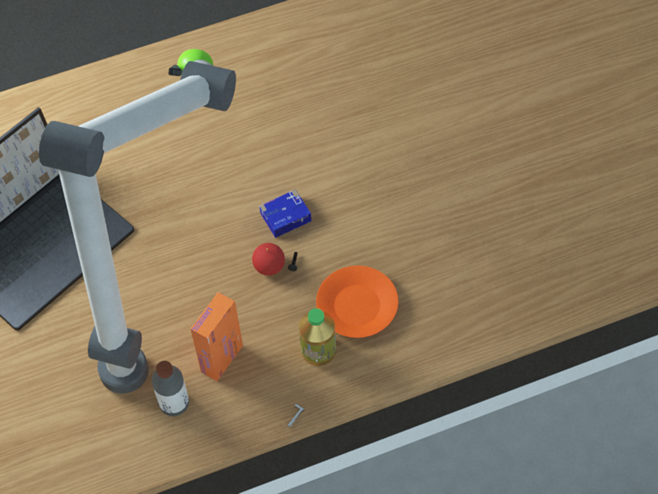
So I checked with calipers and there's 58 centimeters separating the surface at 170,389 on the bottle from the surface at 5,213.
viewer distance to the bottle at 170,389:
257 centimeters.
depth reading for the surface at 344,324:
274 centimeters.
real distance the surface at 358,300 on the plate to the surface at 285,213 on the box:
24 centimeters.
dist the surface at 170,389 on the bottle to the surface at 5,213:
58 centimeters.
